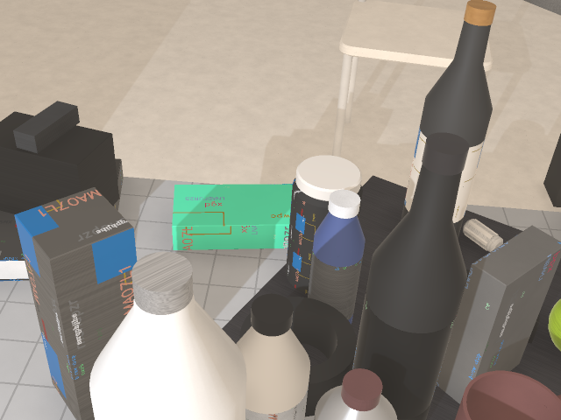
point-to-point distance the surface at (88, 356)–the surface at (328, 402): 0.206 meters.
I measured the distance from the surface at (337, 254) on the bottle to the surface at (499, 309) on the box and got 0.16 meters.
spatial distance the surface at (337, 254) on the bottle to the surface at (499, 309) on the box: 0.16 meters.
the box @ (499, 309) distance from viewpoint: 0.581 meters.
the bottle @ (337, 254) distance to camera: 0.663 meters.
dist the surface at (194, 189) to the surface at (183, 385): 0.535 meters.
